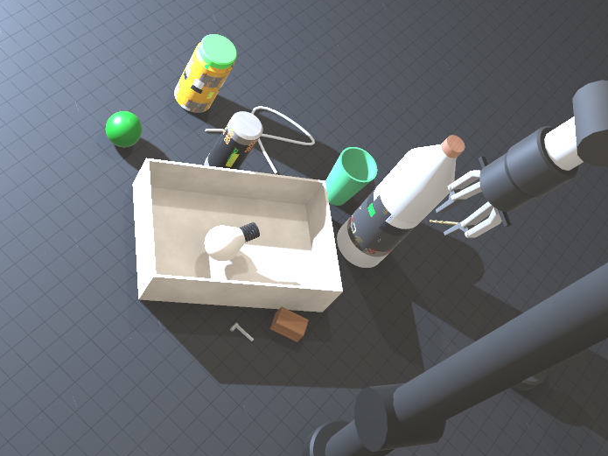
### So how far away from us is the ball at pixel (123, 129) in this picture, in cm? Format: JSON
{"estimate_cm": 157.7}

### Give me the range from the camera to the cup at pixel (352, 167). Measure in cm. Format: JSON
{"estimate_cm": 173.2}

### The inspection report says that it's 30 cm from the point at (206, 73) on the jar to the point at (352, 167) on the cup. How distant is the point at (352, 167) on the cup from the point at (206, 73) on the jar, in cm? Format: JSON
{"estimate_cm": 30}

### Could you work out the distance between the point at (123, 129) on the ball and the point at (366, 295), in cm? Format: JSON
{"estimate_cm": 47.9}

